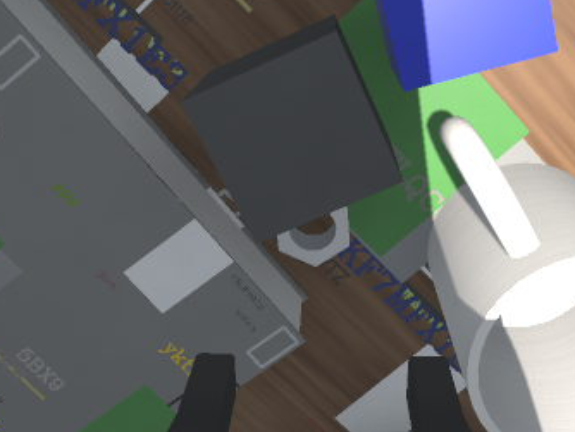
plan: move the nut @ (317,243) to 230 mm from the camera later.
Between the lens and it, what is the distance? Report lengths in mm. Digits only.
251
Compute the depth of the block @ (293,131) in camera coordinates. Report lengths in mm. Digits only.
193
